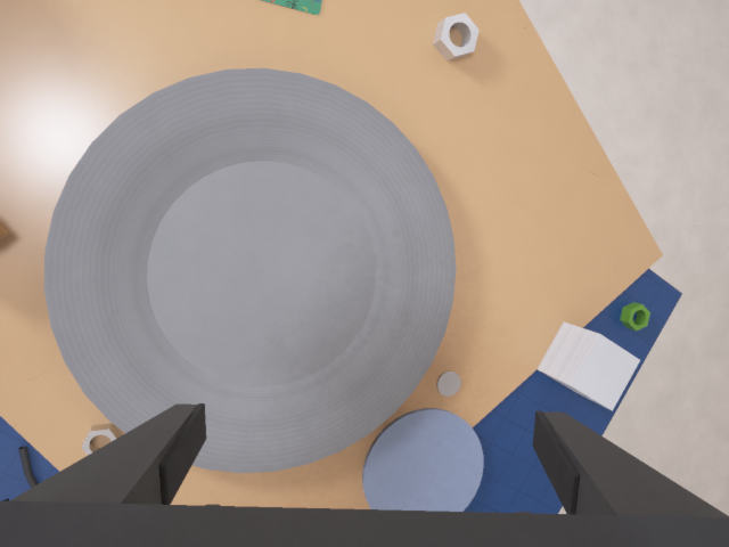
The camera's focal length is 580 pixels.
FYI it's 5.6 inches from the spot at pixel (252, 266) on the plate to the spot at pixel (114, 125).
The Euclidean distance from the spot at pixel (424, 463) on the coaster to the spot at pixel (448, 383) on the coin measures 3 inches.
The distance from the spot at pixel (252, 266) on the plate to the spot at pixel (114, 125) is 5.6 inches.
